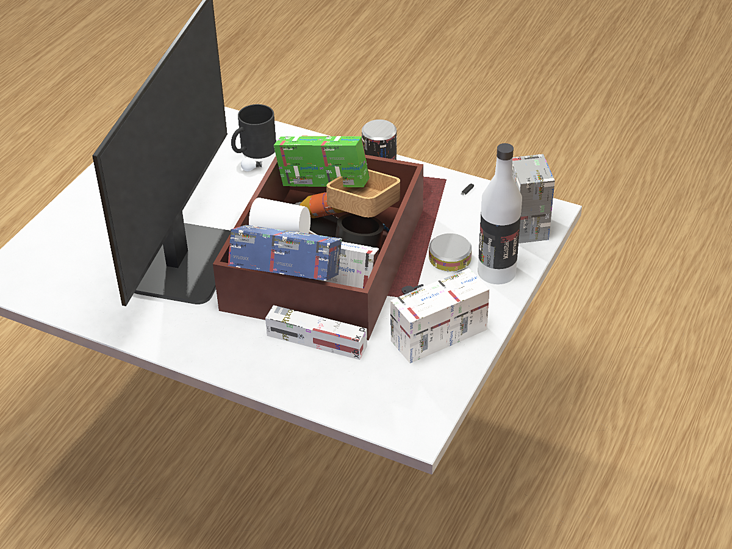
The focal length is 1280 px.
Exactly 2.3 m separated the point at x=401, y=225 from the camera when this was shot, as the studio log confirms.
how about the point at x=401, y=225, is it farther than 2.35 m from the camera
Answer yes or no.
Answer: No
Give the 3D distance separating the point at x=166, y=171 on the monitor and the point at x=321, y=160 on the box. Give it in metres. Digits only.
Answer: 0.31
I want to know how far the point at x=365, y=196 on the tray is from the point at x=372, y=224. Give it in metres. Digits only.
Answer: 0.06
